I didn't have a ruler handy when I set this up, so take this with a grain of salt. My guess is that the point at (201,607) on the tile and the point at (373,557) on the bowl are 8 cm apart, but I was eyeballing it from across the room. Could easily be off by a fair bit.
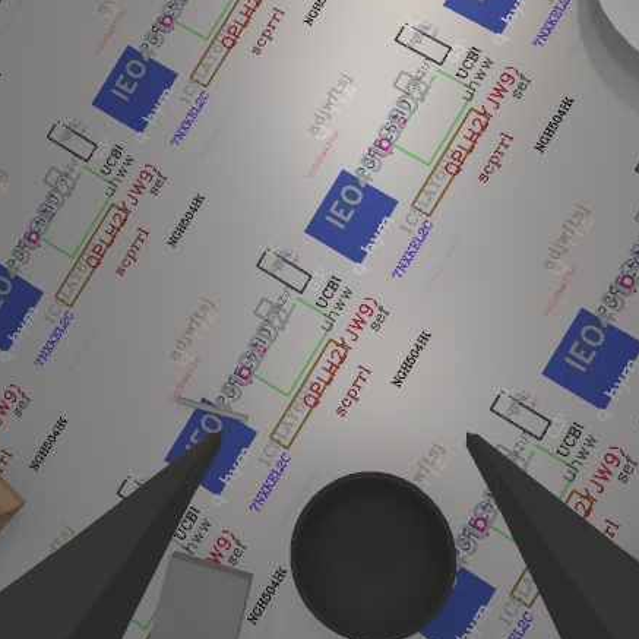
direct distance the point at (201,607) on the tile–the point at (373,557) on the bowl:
10 cm
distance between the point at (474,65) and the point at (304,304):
17 cm
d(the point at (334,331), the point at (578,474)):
16 cm
